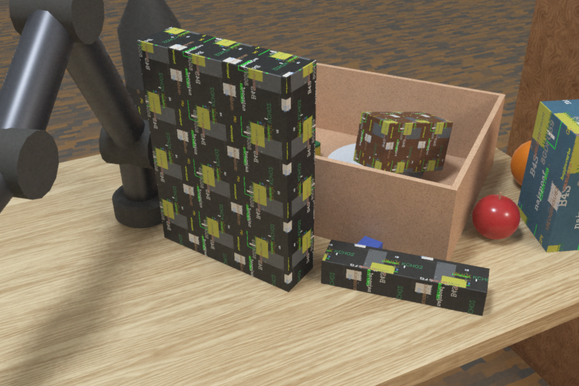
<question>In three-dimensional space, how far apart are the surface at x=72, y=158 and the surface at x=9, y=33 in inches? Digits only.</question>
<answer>68.7</answer>
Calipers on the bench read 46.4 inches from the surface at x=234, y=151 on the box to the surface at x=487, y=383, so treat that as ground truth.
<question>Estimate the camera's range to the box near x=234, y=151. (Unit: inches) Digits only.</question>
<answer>28.6</answer>
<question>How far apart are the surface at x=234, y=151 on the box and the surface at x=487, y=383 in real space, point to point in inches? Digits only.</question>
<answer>46.4</answer>
